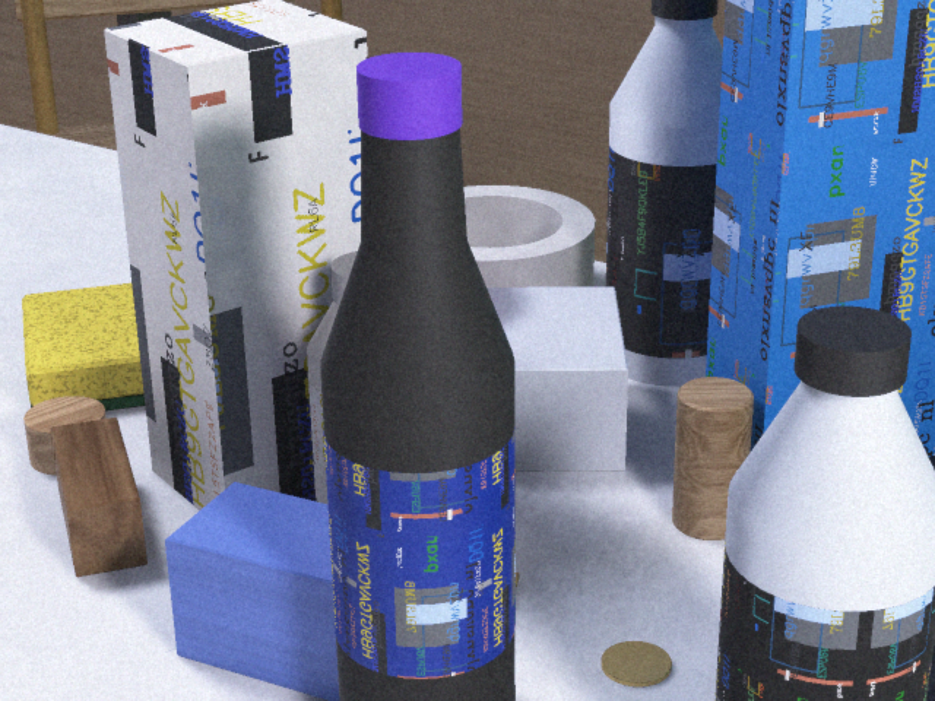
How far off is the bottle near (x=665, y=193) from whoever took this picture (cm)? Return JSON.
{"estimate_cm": 75.9}
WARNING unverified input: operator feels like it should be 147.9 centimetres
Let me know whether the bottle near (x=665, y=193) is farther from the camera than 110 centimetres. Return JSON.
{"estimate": false}
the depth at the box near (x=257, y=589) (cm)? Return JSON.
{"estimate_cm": 57.6}
